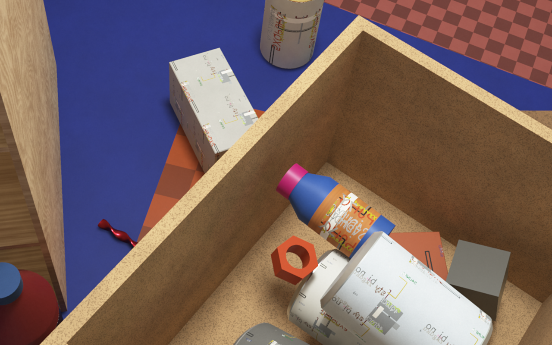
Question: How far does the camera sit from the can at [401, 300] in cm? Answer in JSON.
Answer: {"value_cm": 56.8}

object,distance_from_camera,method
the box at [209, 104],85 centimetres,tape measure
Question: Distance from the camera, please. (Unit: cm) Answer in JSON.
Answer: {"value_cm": 85}

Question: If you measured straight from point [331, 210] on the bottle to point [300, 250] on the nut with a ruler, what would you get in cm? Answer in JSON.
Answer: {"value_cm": 4.3}

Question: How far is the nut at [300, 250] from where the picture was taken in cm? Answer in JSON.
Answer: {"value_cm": 66.3}

